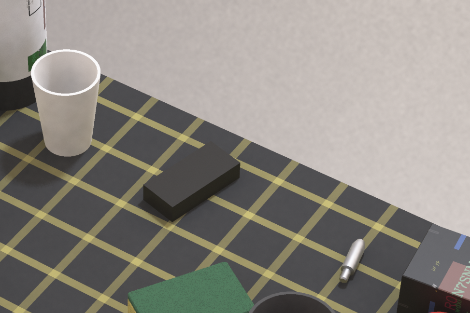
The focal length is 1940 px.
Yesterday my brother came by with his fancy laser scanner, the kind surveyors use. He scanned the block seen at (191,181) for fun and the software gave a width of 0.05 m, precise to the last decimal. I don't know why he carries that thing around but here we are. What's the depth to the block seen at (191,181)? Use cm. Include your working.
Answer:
Physical span ≈ 5.0 cm (given)
Edges: (178, 161), (204, 200)
Apparent span = √((204 − 178)² + (200 − 161)²) = 47 px
Depth = focal length × physical span / apparent span = 1940 × 5.0 / 47 = 206.4 cm
